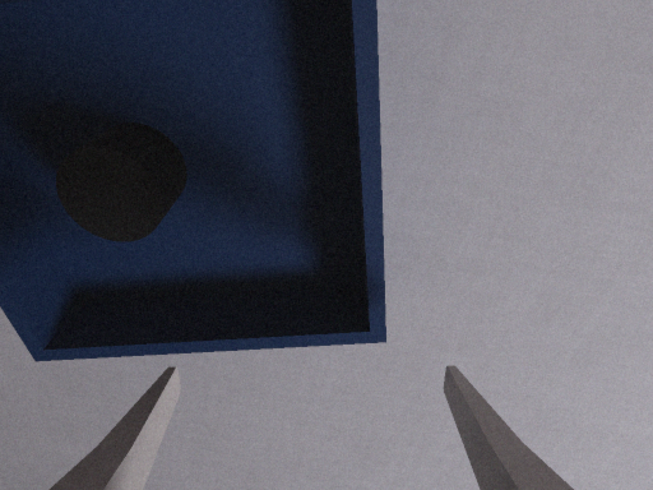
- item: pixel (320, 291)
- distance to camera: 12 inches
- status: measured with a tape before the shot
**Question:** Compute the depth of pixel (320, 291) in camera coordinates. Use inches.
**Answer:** 12 inches.

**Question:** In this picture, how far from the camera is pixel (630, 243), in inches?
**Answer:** About 11.4 inches.

